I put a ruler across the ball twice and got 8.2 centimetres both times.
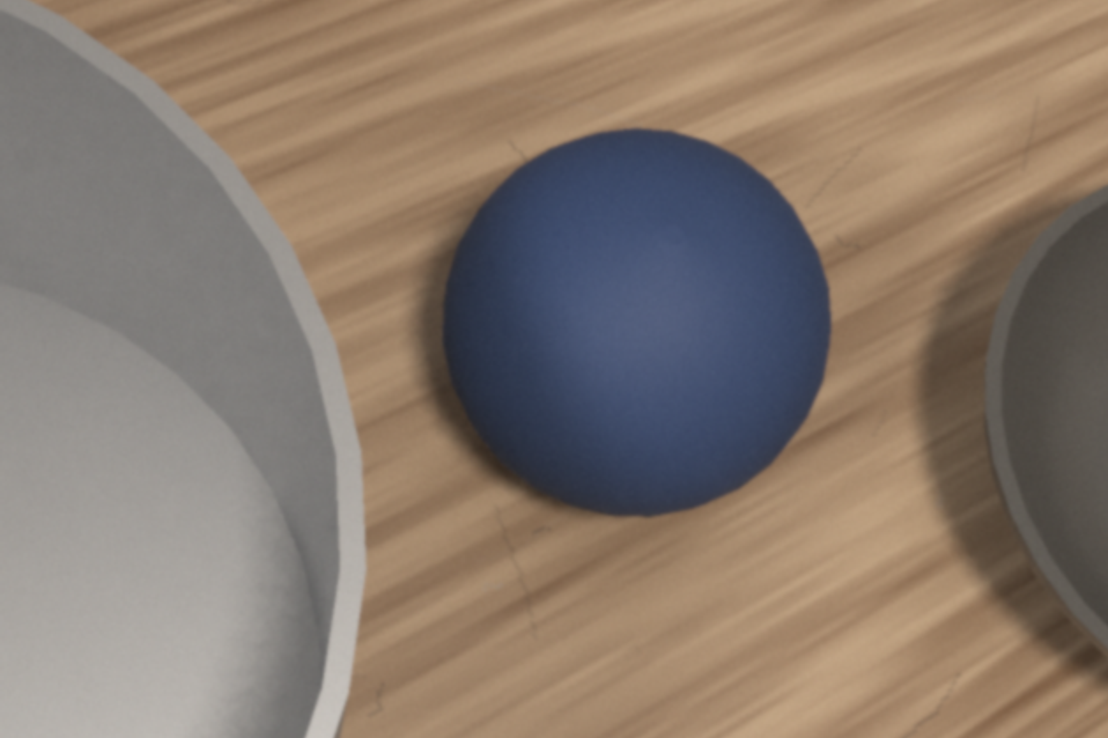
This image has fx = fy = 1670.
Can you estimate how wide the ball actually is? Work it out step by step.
Real span ≈ 8.2 cm (from the question)
Answer: 8.2 cm
